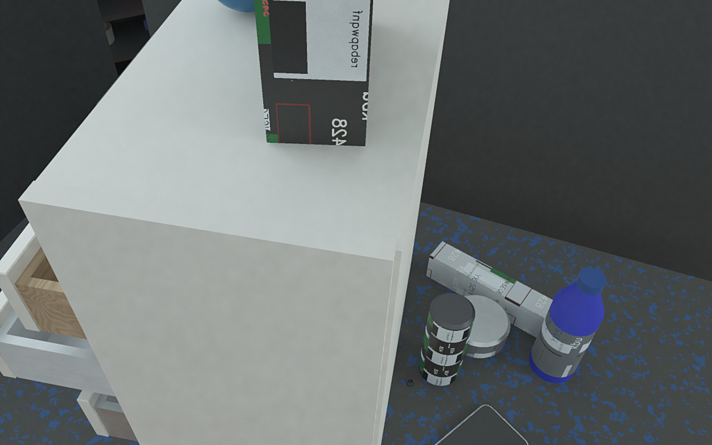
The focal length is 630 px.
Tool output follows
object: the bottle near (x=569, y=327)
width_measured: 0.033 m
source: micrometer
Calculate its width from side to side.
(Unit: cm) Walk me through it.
Physical span ≈ 3.3 cm (as stated)
Answer: 3.3 cm
